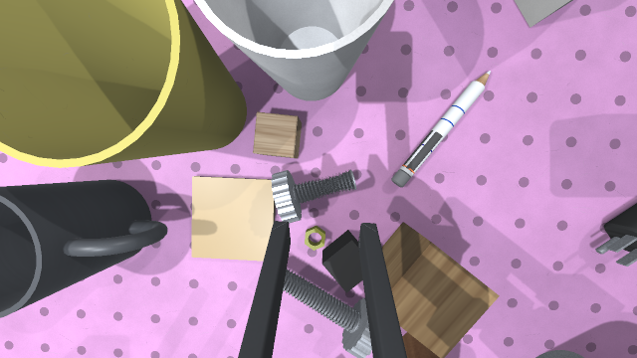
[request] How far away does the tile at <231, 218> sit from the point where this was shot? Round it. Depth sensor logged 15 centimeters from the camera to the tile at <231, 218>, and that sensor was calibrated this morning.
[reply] In camera coordinates, the tile at <231, 218> has a depth of 15 centimeters.
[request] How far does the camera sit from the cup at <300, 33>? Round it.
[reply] Relative to the camera, the cup at <300, 33> sits at a depth of 14 centimeters.
